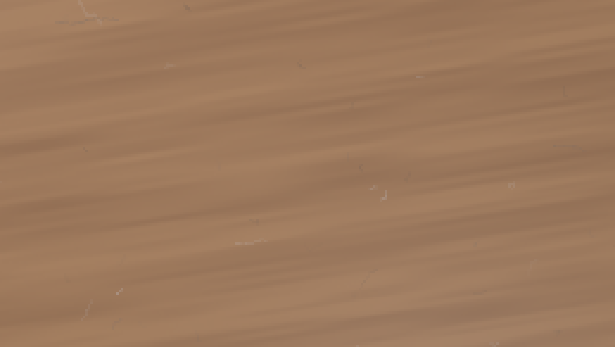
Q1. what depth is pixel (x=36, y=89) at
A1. 6.6 inches

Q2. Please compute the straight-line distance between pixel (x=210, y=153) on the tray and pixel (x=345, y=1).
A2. 1.4 inches

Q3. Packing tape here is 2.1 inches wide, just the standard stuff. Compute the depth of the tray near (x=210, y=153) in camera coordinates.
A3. 6.9 inches

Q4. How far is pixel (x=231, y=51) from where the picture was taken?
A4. 6.7 inches

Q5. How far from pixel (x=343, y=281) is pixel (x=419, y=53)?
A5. 1.7 inches

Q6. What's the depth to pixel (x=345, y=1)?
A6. 6.7 inches

